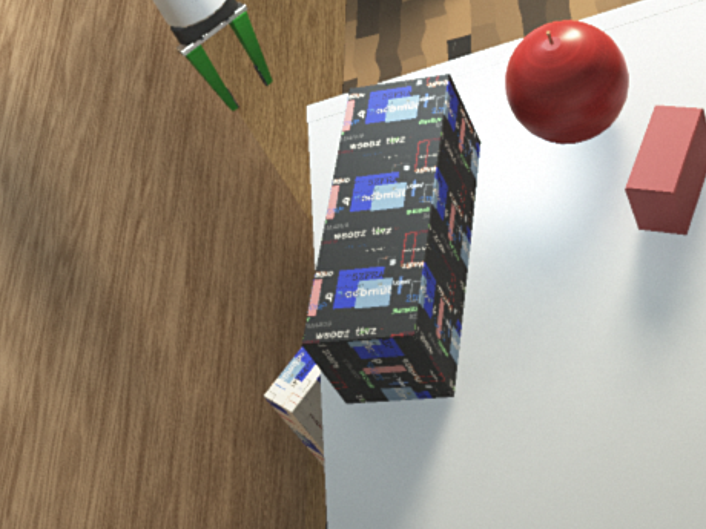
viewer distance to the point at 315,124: 38.7 inches
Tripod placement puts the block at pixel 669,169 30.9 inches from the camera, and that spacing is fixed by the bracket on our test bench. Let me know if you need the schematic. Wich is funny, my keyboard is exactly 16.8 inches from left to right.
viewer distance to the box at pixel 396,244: 31.2 inches
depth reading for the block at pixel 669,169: 30.9 inches
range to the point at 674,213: 31.1 inches
